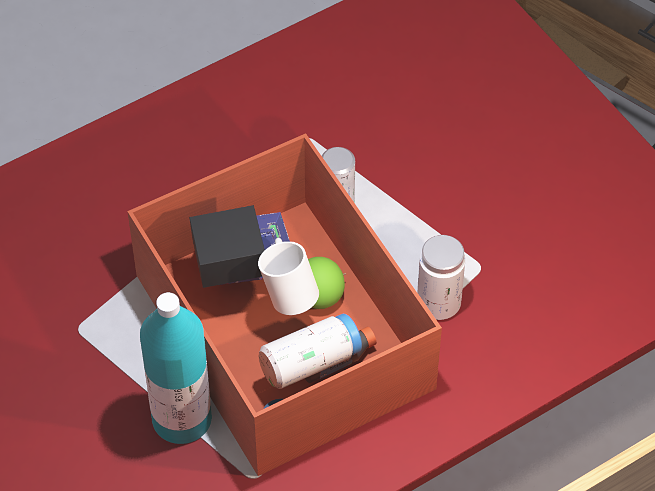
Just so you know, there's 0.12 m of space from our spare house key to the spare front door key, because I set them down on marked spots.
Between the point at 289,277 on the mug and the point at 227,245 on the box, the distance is 0.12 m.
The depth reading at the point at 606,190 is 3.12 m.
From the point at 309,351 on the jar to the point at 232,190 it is 0.31 m.
